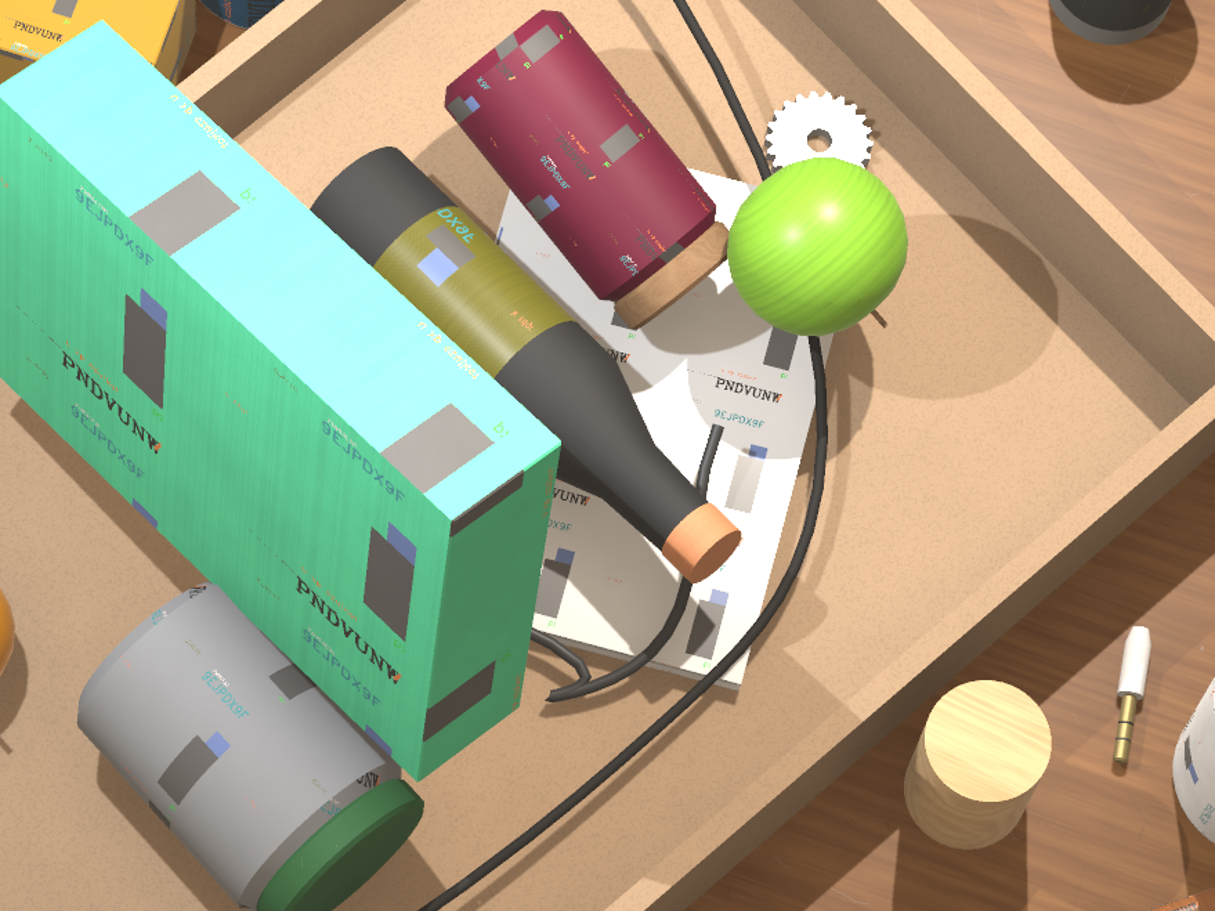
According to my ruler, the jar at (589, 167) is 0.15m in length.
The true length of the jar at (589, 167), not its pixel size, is 0.15m.
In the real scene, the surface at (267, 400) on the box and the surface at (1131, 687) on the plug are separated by 0.49m, point to point.
